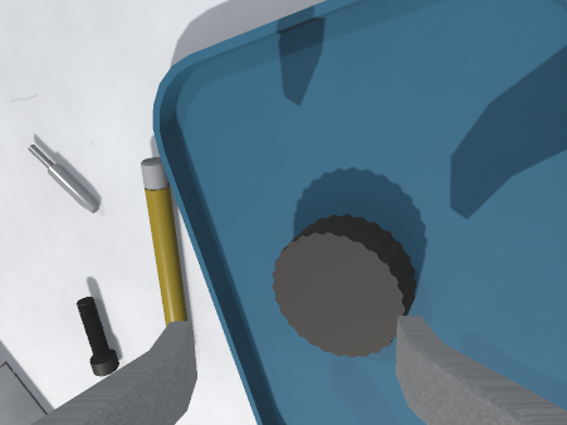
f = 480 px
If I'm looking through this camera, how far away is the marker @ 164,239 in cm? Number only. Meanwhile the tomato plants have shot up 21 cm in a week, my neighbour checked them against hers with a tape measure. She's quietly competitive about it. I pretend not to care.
22.4
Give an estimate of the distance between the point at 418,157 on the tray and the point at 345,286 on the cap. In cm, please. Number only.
5.2
